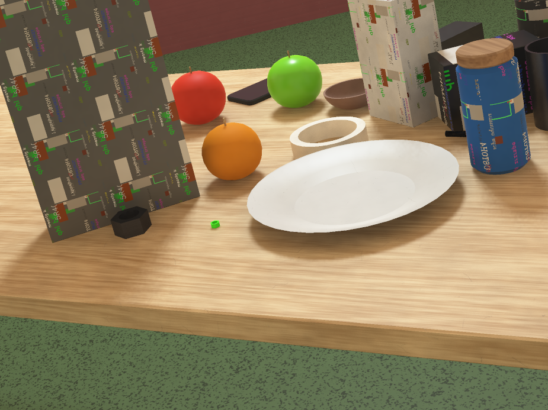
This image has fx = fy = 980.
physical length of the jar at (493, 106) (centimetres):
14.6
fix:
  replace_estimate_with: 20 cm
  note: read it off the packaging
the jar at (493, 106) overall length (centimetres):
20
